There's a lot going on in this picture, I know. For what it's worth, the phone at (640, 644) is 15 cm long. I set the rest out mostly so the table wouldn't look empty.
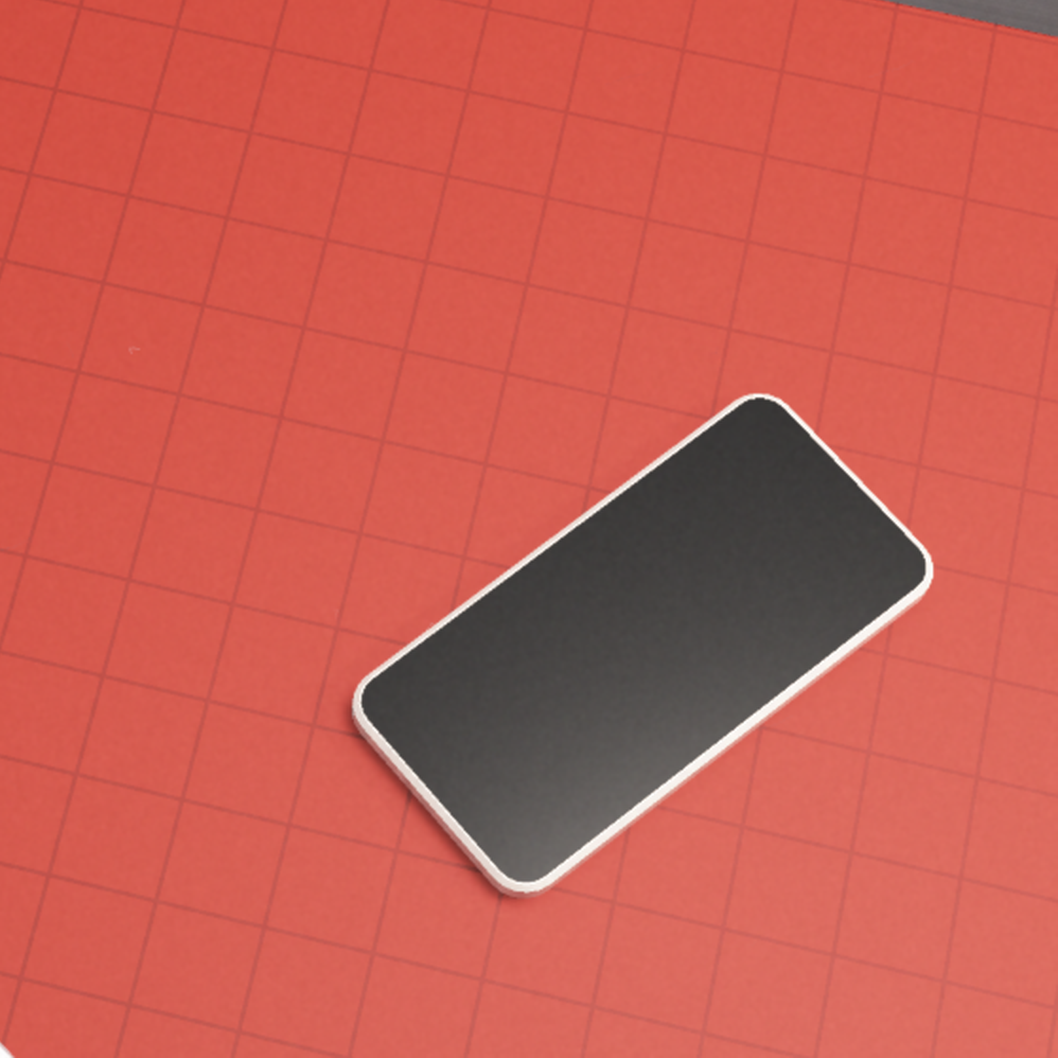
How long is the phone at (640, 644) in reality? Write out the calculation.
Actual span = 15.0 cm (from the question)
No estimate is needed, so the answer is 15.0 cm.
